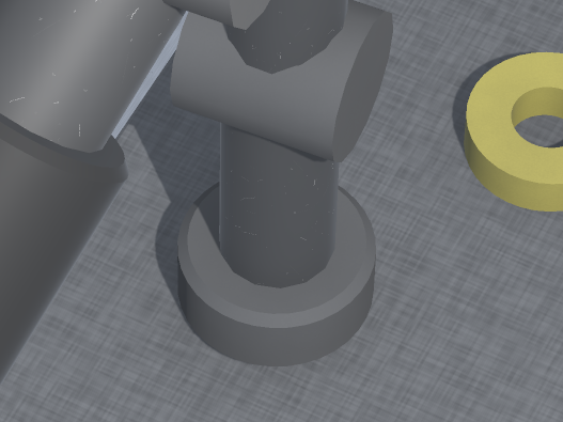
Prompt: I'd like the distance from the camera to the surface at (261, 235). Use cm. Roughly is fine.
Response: The camera is 157 centimeters from the surface at (261, 235).

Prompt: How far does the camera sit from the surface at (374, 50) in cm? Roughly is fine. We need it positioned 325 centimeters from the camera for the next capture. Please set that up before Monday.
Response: It's 150 centimeters away.

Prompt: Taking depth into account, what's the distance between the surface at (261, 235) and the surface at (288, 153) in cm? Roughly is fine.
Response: Close to 6 centimeters.

